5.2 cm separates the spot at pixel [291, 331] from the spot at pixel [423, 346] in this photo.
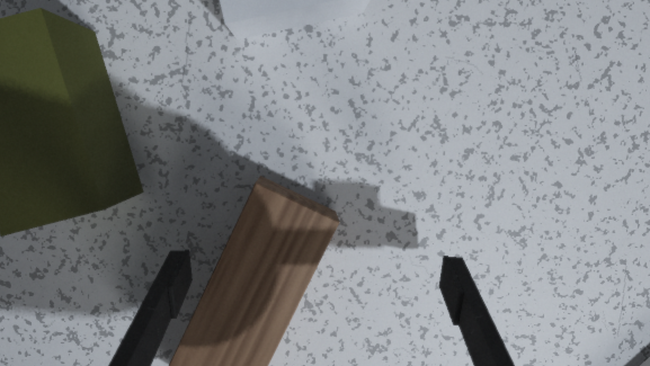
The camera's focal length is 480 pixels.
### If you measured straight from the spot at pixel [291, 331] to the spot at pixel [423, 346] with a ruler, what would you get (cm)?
5.2 cm

